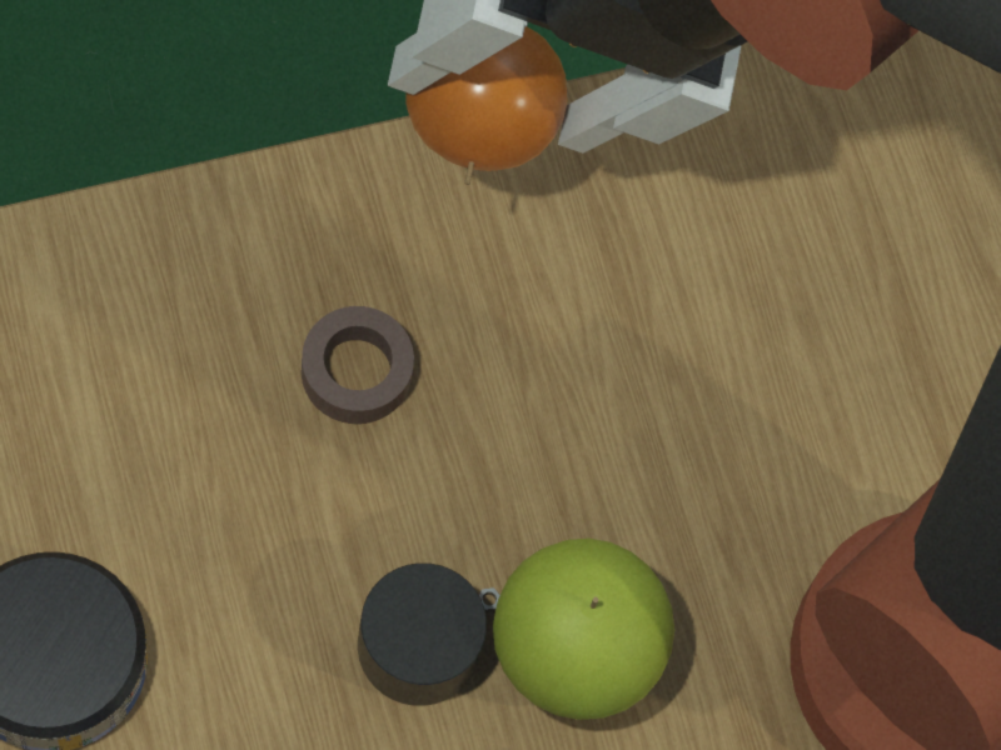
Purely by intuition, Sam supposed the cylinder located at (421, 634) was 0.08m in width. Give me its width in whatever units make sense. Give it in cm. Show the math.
Distance from the camera: about 133.6 cm
Opposite edges: (361, 622), (482, 646)
Span in the image = sqrt((482 - 361)^2 + (646 - 622)^2) = 123 px
Focal length: about 3020 px
Actual span = distance from the camera * span in the image / focal length = 133.6 * 123 / 3020 = 5.4 cm
